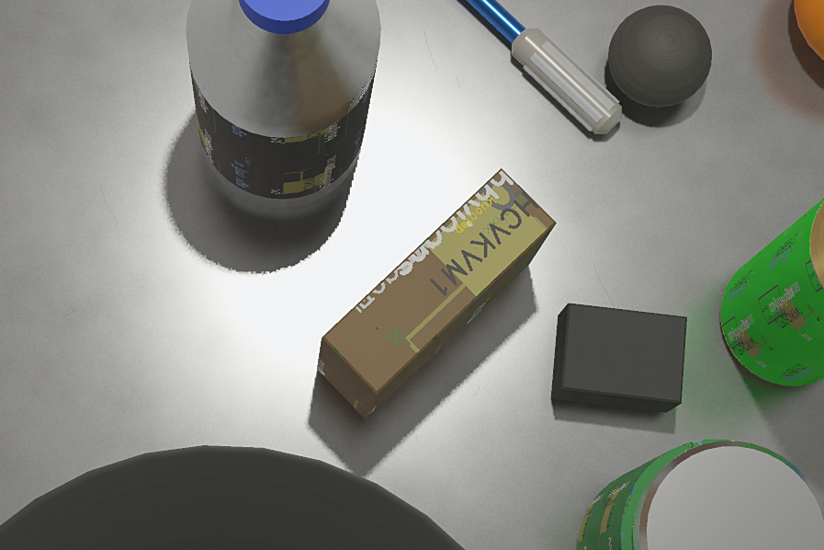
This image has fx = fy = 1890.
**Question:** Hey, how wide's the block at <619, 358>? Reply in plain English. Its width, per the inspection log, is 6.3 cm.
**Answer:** You said it's 6.3 cm.

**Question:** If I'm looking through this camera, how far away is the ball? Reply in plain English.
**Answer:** 96.3 cm from the camera.

